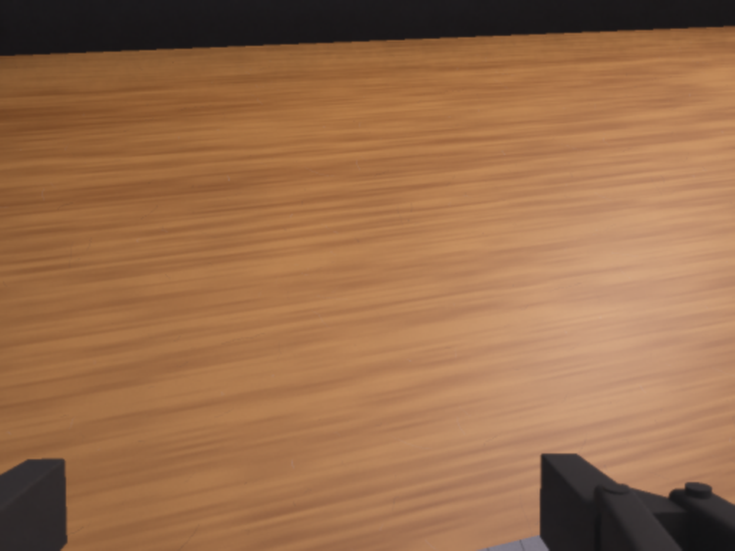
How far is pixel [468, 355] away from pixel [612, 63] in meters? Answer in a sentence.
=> Measured point to point, pixel [468, 355] and pixel [612, 63] are 0.319 m apart.
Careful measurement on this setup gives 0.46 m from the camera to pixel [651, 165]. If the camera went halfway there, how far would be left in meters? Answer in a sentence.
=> It works out to 0.23 m.
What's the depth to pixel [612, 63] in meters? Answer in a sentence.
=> Along the camera's viewing axis, pixel [612, 63] is 0.537 m out.
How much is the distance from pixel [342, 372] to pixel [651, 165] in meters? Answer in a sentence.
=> The vector from pixel [342, 372] to pixel [651, 165] has a length of 0.277 m.
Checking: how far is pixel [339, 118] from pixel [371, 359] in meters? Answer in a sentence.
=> From pixel [339, 118] to pixel [371, 359] it is 0.188 m.
